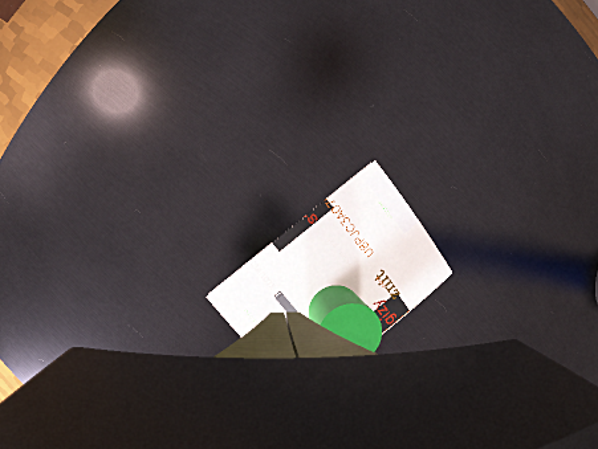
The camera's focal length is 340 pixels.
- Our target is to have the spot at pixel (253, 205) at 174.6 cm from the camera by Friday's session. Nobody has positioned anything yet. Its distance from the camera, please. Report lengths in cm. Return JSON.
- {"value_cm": 29.5}
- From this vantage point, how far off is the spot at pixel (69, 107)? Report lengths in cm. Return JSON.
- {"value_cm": 27.5}
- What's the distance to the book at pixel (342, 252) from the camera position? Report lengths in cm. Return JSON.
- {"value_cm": 29}
